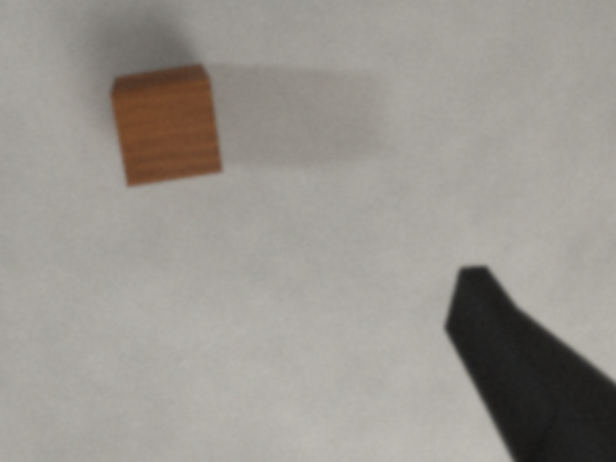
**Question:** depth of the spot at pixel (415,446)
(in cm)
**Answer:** 33.9 centimeters

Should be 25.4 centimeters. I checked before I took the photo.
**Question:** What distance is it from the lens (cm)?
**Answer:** 25.4 centimeters

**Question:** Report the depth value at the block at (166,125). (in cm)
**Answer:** 14.7 centimeters

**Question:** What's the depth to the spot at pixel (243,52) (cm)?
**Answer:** 16.9 centimeters

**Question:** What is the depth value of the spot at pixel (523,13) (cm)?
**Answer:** 18.7 centimeters

